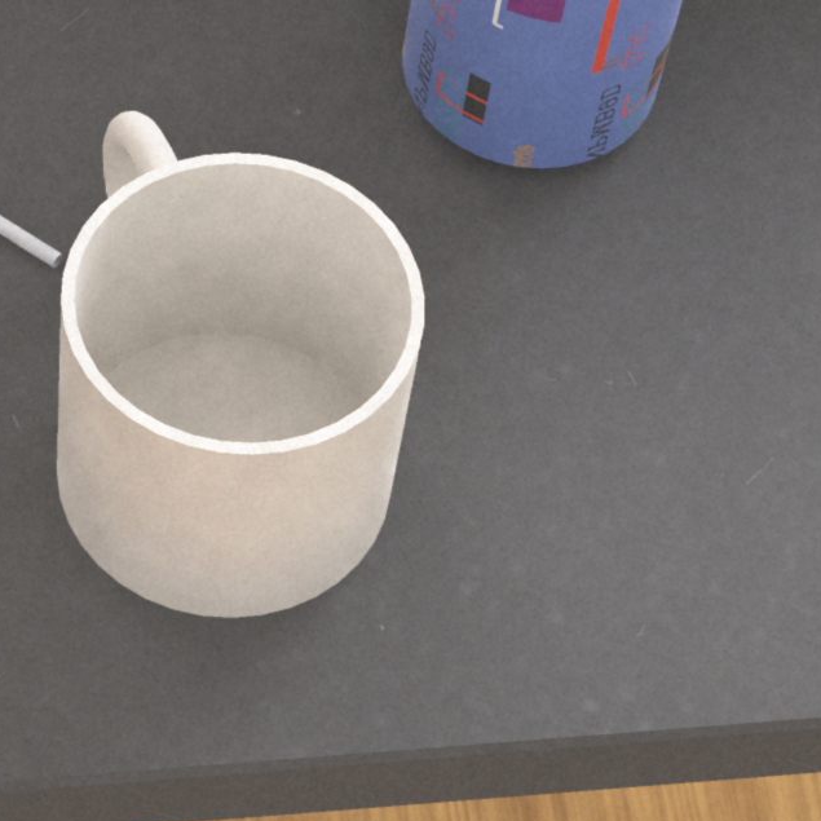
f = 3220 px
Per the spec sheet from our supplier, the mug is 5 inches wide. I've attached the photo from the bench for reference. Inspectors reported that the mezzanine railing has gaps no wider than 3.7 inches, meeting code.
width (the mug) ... 5 inches.
